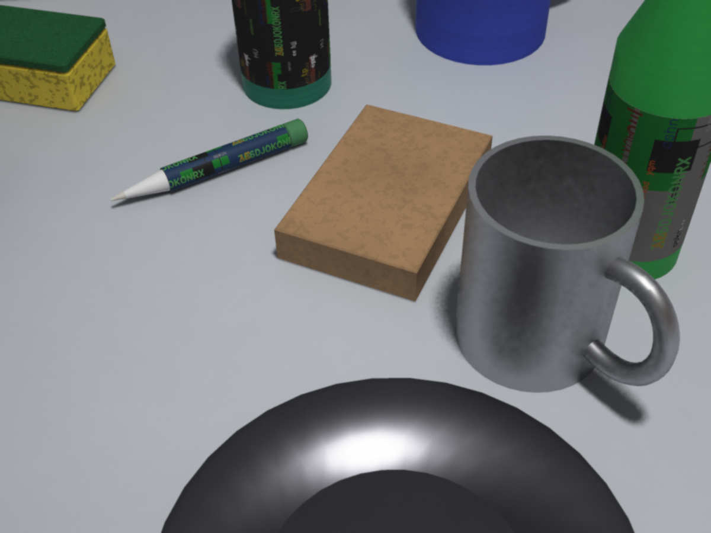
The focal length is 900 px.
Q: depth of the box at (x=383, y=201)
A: Approximately 18 in.
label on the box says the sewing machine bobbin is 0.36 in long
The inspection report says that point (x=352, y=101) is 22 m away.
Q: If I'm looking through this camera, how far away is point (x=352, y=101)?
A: It looks closer to 22 in, so I'd double-check that 22 m.
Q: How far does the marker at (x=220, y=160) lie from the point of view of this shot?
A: Approximately 20 in.
